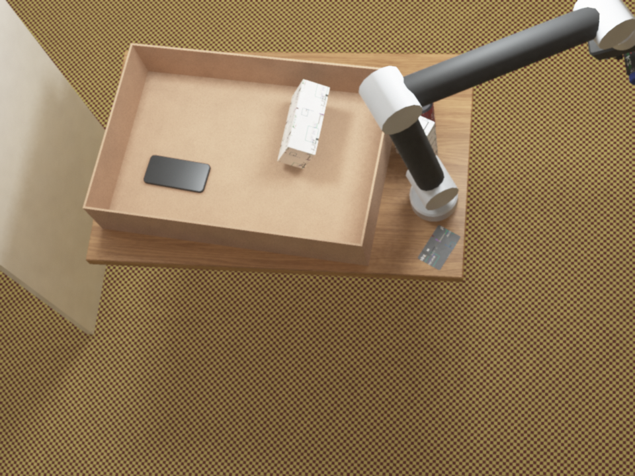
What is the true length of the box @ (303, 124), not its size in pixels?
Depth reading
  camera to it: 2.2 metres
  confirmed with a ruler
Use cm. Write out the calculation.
Depth ≈ 220.0 cm (your figure)
Edges: (294, 165), (313, 83)
Size in pixels = √((313 − 294)² + (165 − 83)²) = 84 px
Focal length ≈ 1030 px
Real size = depth × size in pixels ÷ focal length = 220.0 × 84 ÷ 1030 = 17.9 cm
